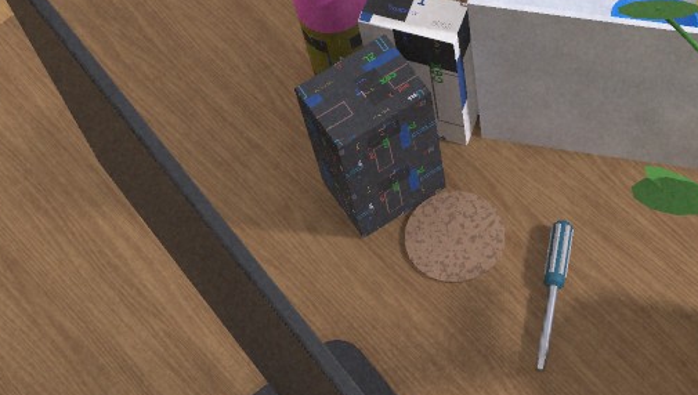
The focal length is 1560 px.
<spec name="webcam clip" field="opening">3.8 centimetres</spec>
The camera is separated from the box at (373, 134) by 125.6 centimetres.
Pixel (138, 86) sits 149.5 centimetres from the camera.
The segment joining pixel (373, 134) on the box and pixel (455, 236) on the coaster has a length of 16.5 centimetres.
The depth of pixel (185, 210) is 89 centimetres.
